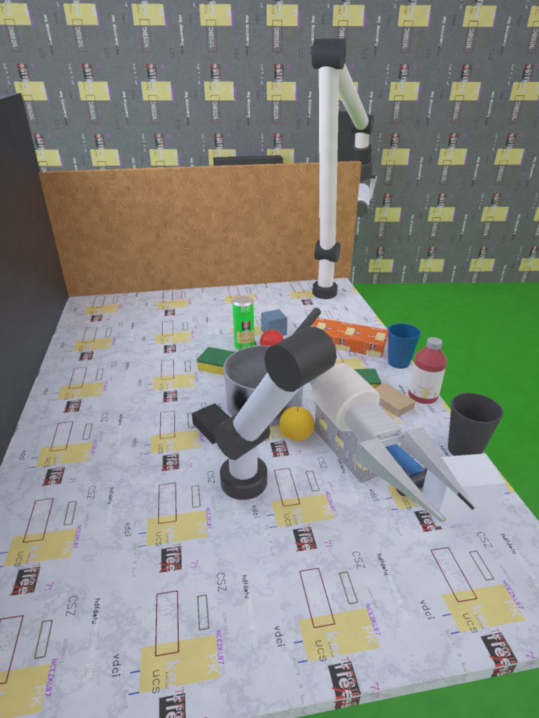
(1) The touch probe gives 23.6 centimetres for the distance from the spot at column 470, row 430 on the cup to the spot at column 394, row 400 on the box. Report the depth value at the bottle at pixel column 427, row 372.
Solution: 120.2 centimetres
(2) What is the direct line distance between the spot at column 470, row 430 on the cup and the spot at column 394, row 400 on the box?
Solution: 23.6 centimetres
